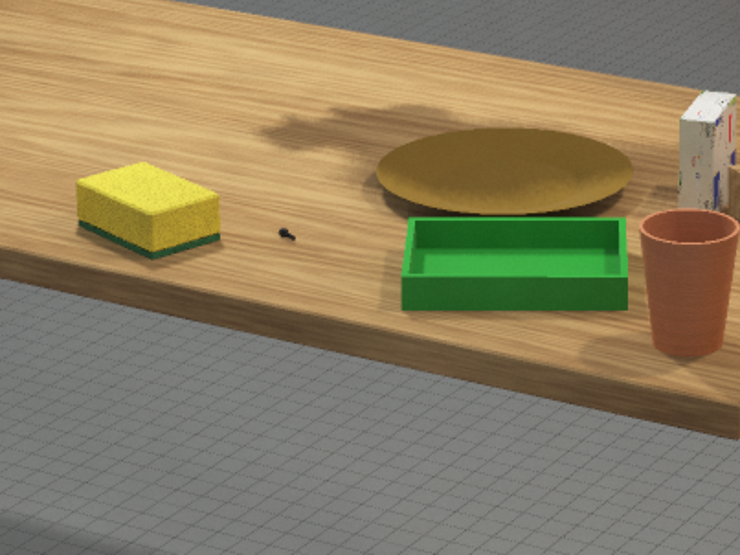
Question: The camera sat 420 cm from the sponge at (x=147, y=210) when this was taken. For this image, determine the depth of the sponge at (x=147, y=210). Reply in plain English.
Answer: Based on your figure, 420 cm.

